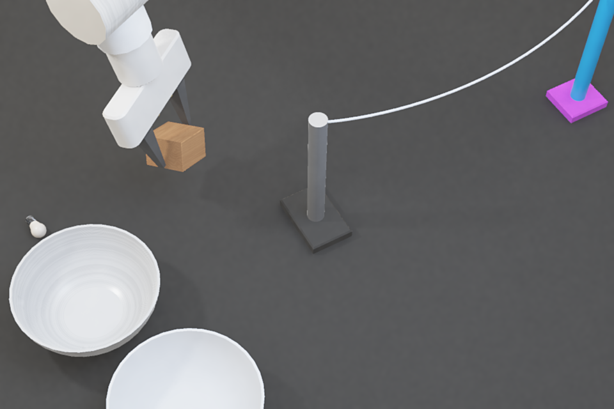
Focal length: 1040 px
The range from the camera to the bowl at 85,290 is 4.4 feet.
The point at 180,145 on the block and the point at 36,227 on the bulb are 0.8 feet apart.
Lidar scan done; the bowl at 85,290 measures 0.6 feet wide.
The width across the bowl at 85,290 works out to 0.6 feet.
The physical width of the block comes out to 0.2 feet.
